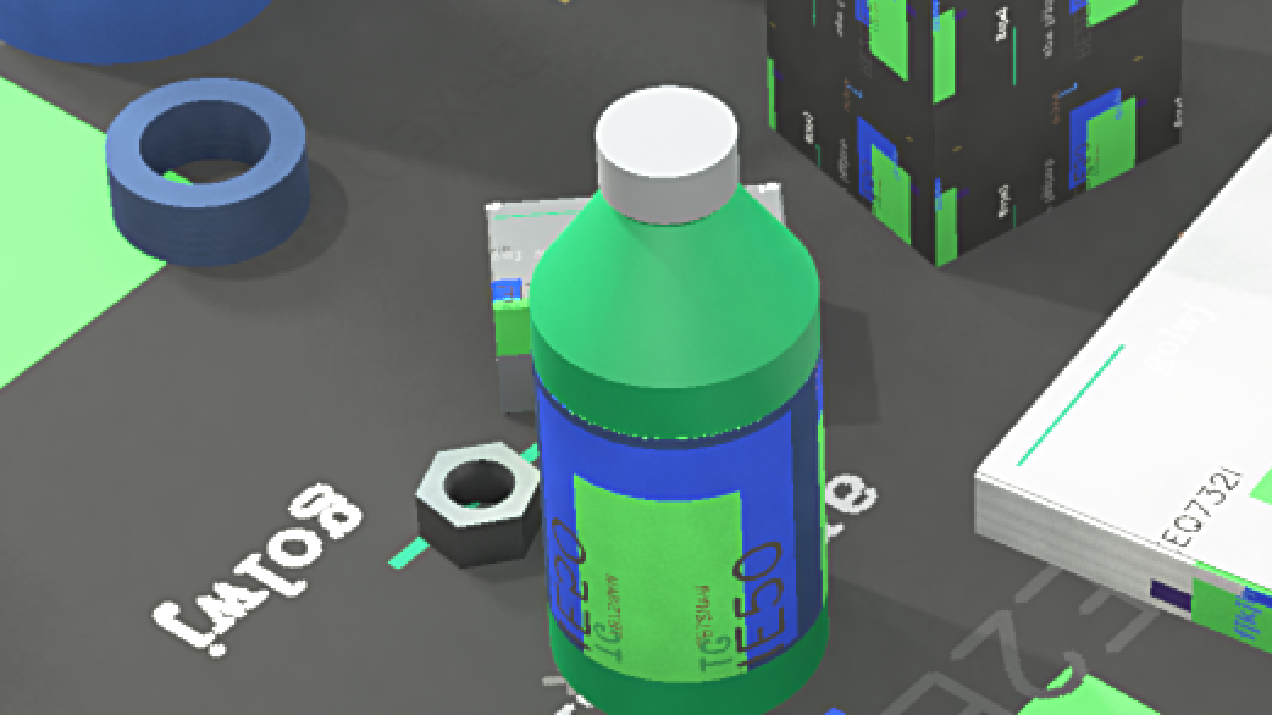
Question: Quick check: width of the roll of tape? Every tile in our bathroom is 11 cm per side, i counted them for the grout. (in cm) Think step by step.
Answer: Depth ~ 163.4 cm
Endpoints: (108, 172), (306, 172)
Size in pixels = 306 - 108 = 198 px
Focal length ~ 6780 px
Actual size = depth * size in pixels / focal length = 163.4 * 198 / 6780 = 4.8 cm
